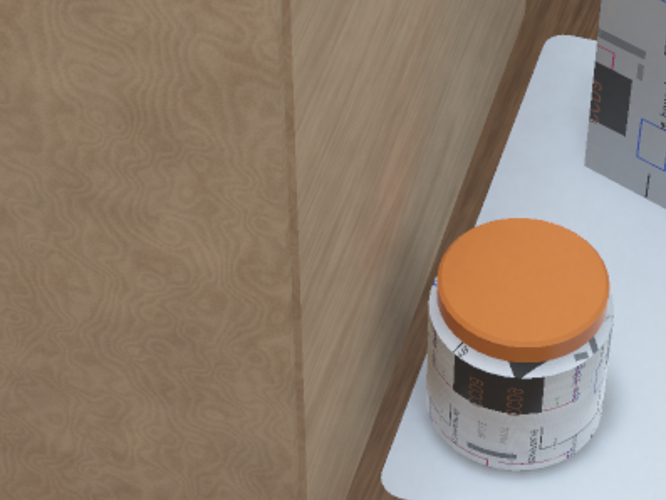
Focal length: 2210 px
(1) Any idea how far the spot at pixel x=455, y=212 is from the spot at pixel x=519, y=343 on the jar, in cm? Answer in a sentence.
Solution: The direct distance between the spot at pixel x=519, y=343 on the jar and the spot at pixel x=455, y=212 works out to 19.9 cm.
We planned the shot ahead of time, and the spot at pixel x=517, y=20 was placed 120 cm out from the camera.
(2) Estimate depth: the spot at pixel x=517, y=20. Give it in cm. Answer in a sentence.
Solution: The distance from the camera to the spot at pixel x=517, y=20 is 120 cm.
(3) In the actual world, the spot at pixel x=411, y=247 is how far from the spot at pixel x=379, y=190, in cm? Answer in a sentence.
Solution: Between the spot at pixel x=411, y=247 and the spot at pixel x=379, y=190, the distance is 10.9 cm.
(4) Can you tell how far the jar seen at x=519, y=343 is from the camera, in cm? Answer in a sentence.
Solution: The z-distance from the camera to the jar seen at x=519, y=343 is 94.8 cm.
